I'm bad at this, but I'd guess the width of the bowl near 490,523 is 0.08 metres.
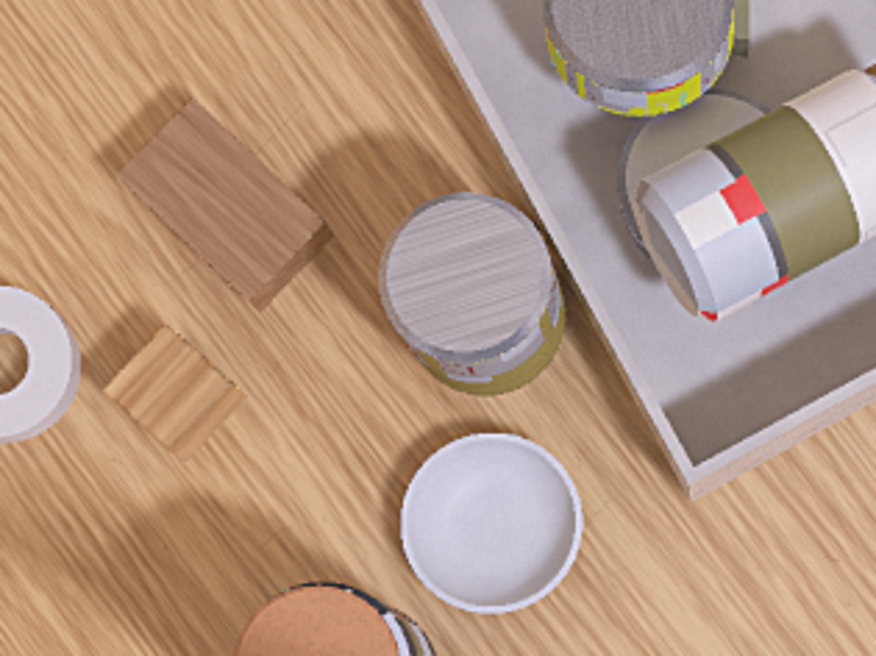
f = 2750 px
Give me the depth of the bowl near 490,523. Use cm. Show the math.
True size ≈ 8.2 cm
Endpoints: (428, 586), (556, 458)
Apparent size = √((556 - 428)² + (586 - 458)²) = 181 px
Distance = focal length × true size / apparent size = 2750 × 8.2 / 181 = 124.6 cm
